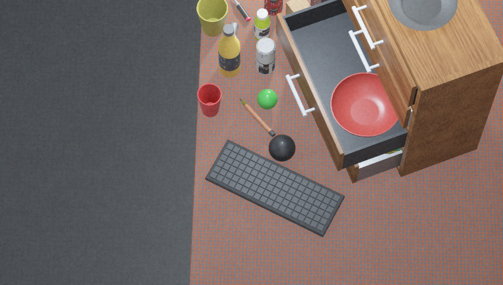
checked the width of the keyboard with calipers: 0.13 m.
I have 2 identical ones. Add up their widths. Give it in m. 0.26 m.
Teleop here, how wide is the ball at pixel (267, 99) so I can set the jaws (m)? 0.05 m.
